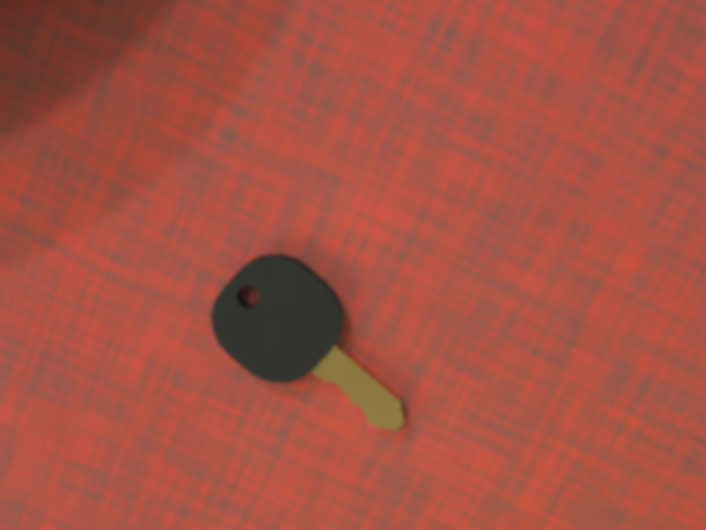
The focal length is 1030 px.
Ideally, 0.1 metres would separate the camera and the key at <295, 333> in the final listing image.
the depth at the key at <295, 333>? 0.18 metres
